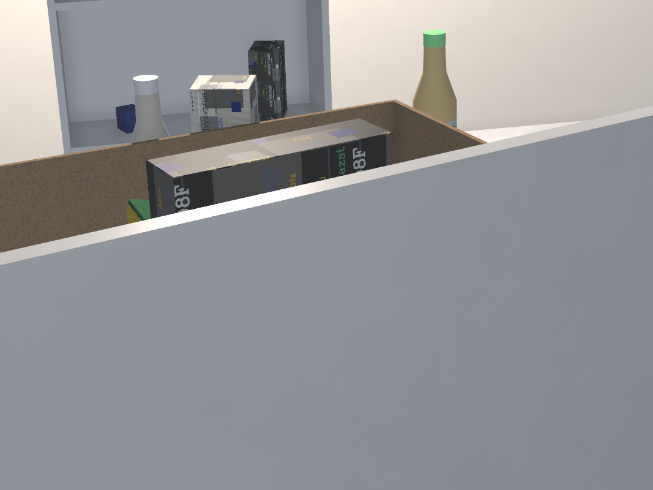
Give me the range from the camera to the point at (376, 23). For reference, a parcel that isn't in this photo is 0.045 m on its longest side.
4.471 m, roughly.

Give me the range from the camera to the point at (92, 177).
Estimated at 1.486 m.

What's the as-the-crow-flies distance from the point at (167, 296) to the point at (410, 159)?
approx 0.801 m

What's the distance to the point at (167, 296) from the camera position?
Close to 0.86 m.

